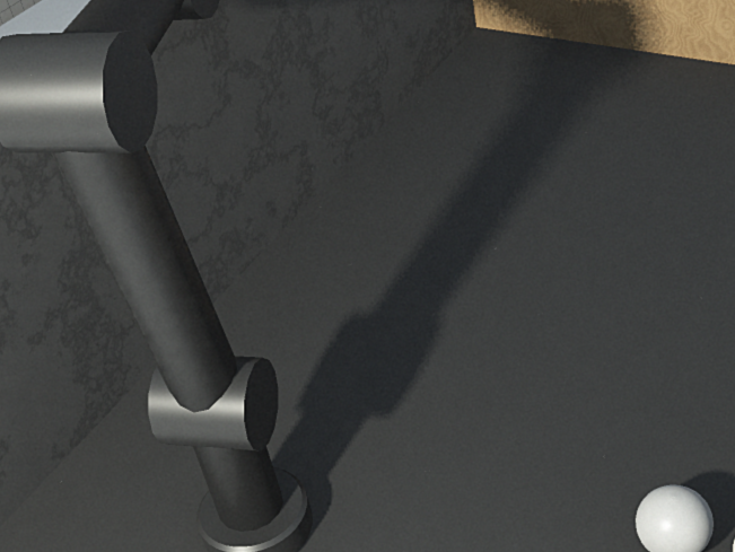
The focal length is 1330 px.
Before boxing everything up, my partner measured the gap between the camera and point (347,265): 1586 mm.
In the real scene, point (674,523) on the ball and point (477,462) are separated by 234 mm, point to point.
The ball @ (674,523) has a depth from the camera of 1135 mm.
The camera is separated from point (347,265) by 1586 mm.
